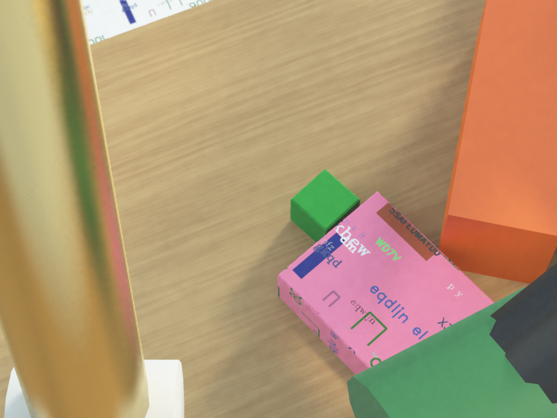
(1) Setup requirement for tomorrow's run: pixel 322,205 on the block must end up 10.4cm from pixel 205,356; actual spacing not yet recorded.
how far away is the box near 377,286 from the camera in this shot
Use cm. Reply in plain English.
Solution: The camera is 69.1cm from the box near 377,286.
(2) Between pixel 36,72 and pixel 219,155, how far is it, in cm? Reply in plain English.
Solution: ~41.7cm
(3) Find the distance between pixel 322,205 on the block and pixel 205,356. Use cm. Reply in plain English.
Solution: It comes to 10cm.
